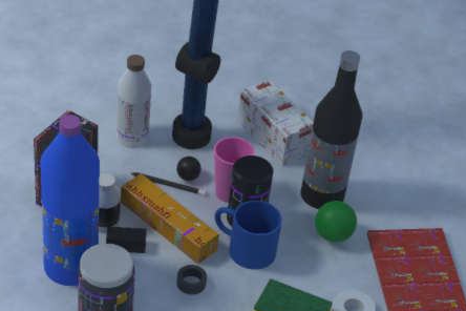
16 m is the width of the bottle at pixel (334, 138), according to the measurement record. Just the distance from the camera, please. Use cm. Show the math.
16 m can't be right, so I'll go by the picture.
Actual size: about 7.2 cm
Opposite edges: (313, 125), (357, 134)
Apparent size = sqrt((357 - 313)^2 + (134 - 125)^2) = 45 px
Focal length: about 1240 px
Distance = focal length * actual size / apparent size = 1240 * 7.2 / 45 = 198.4 cm
